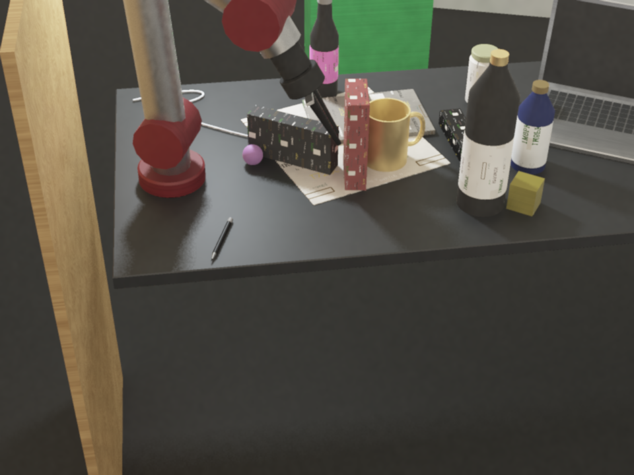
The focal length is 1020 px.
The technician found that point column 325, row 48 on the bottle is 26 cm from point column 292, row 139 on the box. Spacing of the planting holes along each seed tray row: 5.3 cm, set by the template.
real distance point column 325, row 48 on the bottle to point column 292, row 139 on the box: 26 cm
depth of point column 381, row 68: 340 cm
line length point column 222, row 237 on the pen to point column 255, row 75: 234 cm
